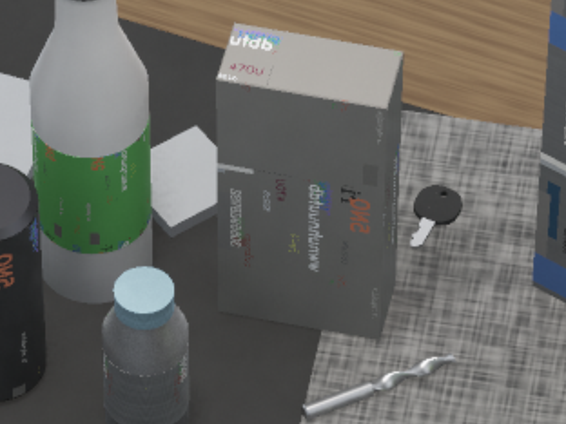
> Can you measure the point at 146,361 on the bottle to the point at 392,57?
0.6 feet
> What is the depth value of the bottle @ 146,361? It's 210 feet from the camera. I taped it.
About 8 feet, going by the photo. Is 210 feet a typo?
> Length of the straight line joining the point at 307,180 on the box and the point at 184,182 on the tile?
0.5 feet
